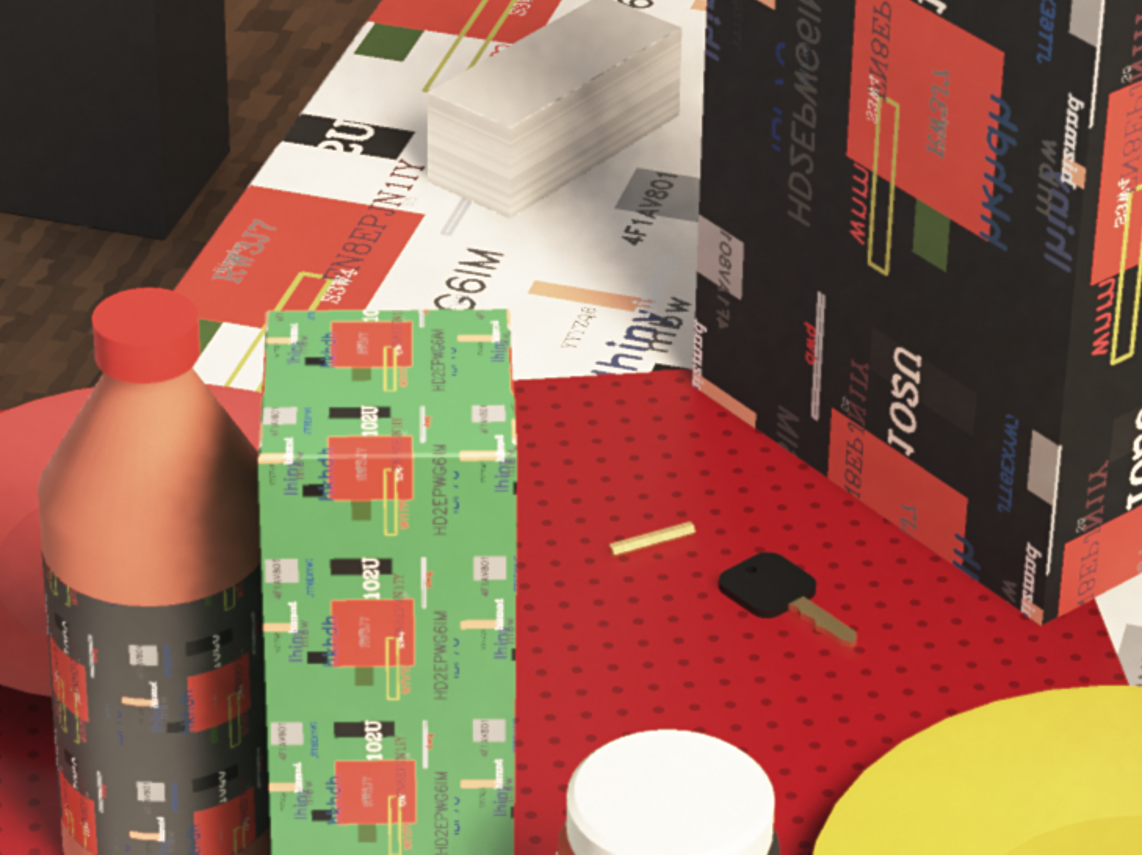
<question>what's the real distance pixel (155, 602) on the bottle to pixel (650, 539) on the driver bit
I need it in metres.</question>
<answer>0.264 meters</answer>
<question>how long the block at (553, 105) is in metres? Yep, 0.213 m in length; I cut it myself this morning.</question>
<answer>0.213 meters</answer>
